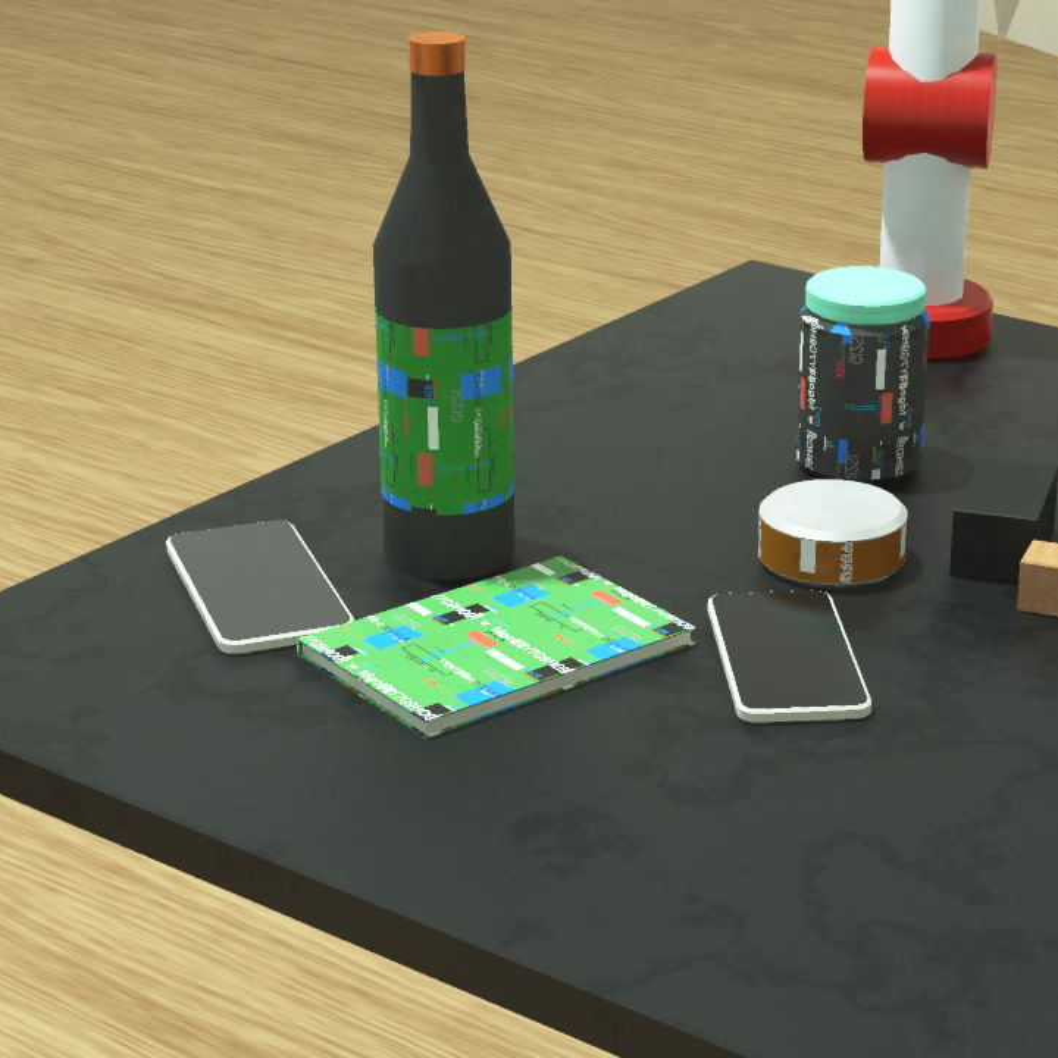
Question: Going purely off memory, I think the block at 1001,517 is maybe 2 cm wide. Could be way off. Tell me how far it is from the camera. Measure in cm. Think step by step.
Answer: Physical size ≈ 5.7 cm
Endpoints: (954, 515), (1052, 526)
Size in the image = sqrt((1052 - 954)^2 + (526 - 515)^2) = 99 px
Focal length ≈ 2630 px
Distance = focal length * physical size / size in the image = 2630 * 5.7 / 99 = 151.4 cm
